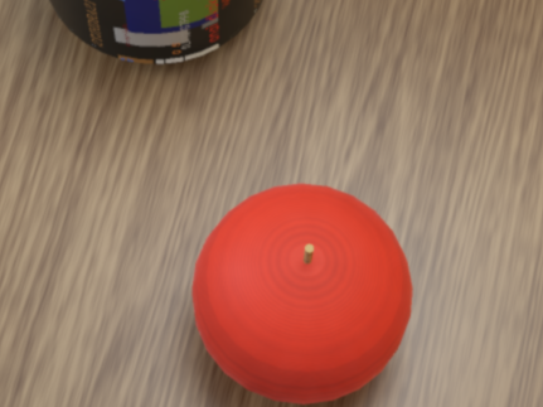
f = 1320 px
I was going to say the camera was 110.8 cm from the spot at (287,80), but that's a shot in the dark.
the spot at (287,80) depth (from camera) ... 47.4 cm
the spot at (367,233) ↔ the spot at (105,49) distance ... 13.1 cm
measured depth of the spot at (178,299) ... 44.2 cm
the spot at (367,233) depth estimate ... 39.2 cm
